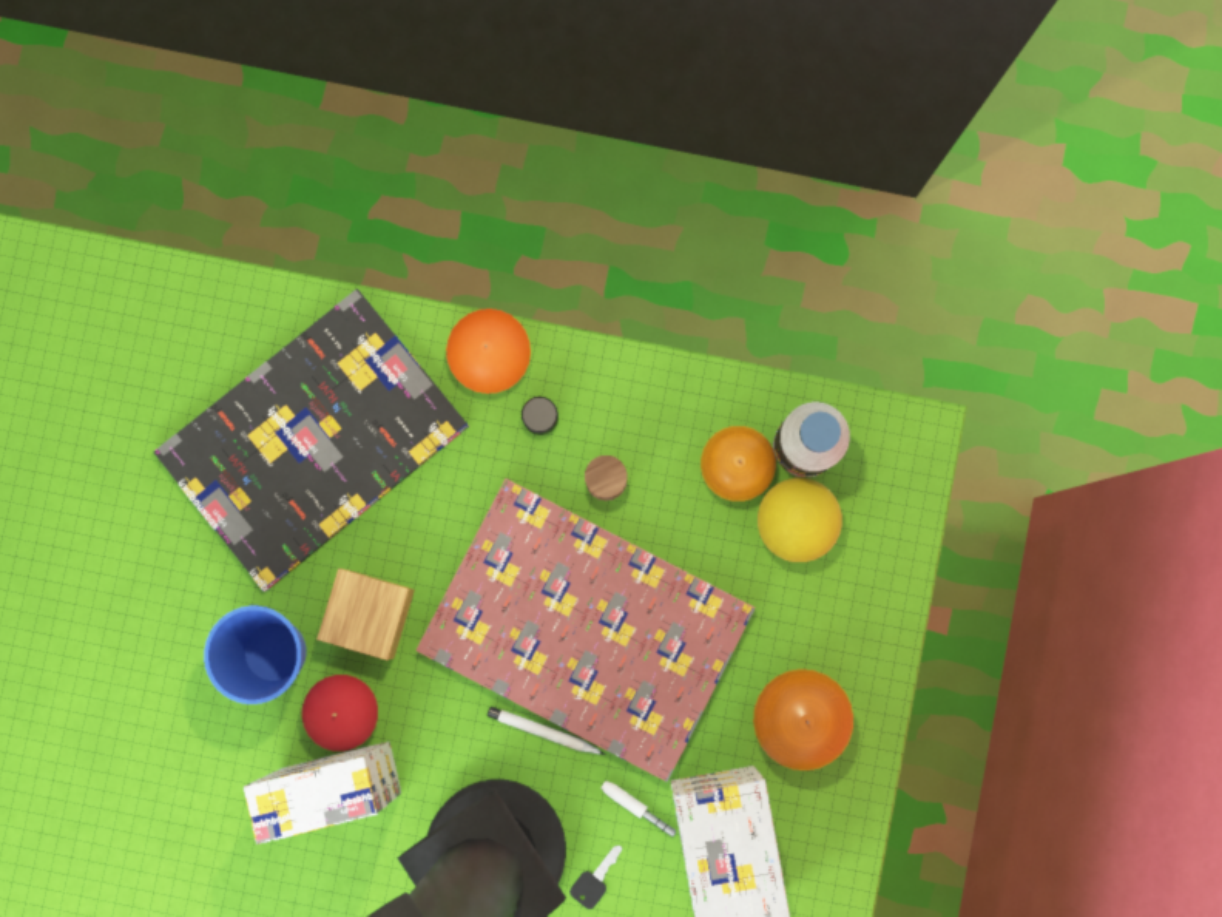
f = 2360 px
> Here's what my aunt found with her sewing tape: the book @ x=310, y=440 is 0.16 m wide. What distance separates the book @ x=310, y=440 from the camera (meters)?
The depth is 2.13 m.
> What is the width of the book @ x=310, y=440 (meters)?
0.16 m wide.
